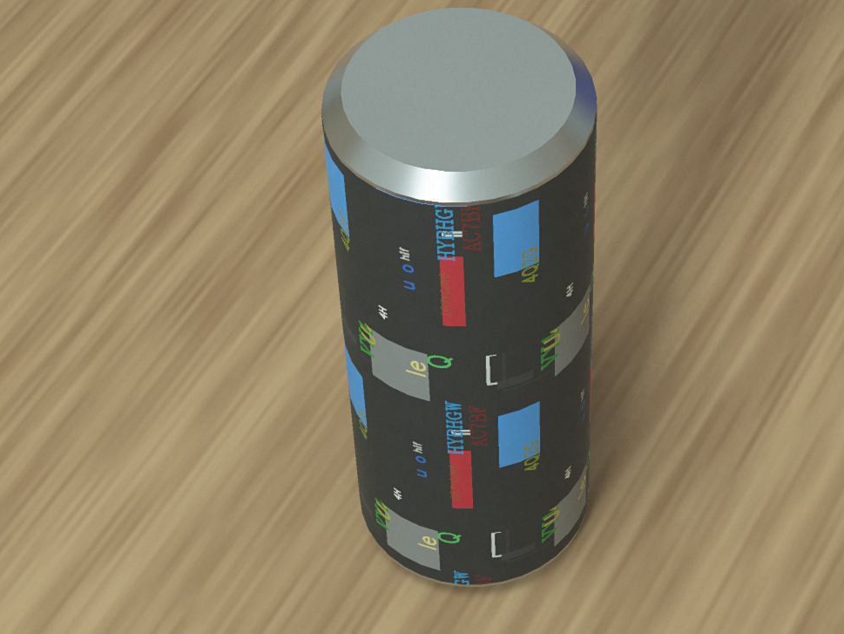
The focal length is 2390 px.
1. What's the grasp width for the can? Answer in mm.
51 mm
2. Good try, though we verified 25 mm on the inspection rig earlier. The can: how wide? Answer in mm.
25 mm
